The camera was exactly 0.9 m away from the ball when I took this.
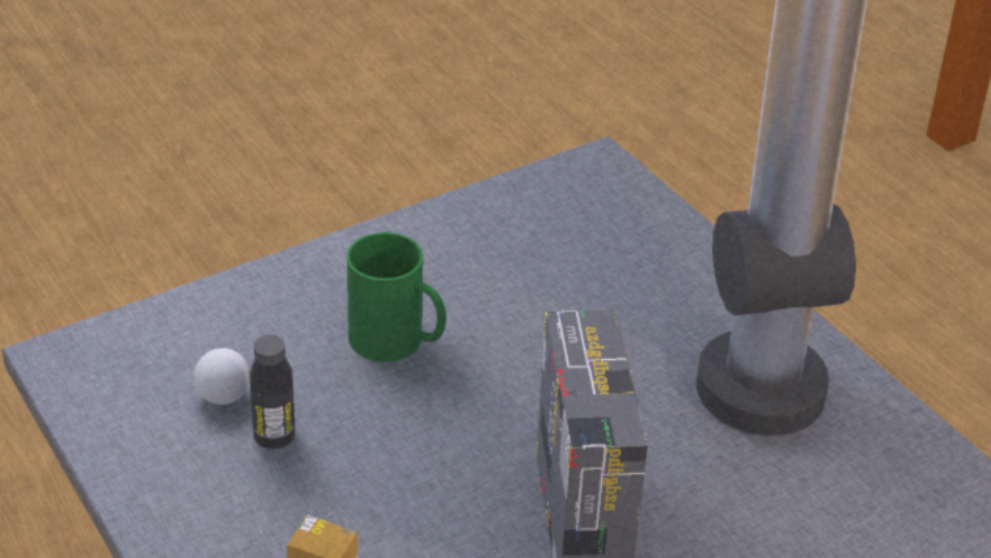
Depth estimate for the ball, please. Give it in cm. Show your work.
Distance from the camera: about 90.0 cm (given)
So the depth is 90.0 cm.
